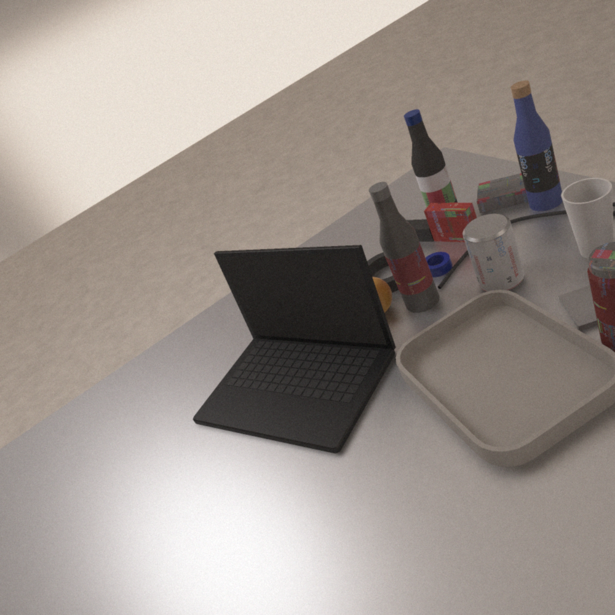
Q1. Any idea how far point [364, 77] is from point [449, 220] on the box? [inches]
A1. Looks like 153.8 in.

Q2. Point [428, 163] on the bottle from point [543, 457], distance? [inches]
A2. Roughly 23.9 in.

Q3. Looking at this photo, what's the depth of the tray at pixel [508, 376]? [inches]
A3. Close to 33.6 in.

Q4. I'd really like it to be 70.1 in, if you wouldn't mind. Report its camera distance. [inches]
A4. Close to 33.6 in.

